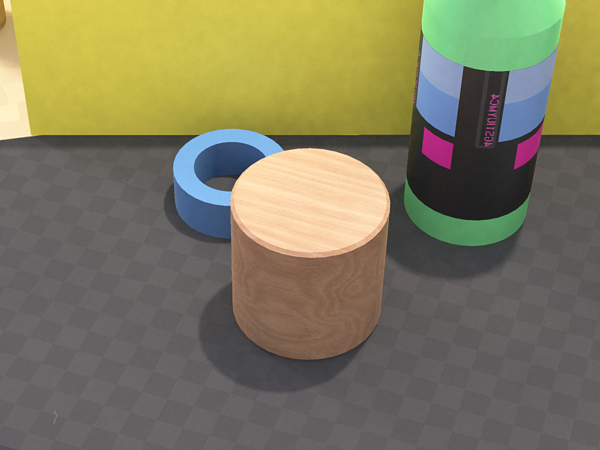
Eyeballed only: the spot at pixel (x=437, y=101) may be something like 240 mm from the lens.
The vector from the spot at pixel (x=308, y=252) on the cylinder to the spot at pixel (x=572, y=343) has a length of 121 mm.
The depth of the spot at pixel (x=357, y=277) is 496 mm.
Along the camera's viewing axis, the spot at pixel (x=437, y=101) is 525 mm out.
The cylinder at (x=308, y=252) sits 481 mm from the camera.
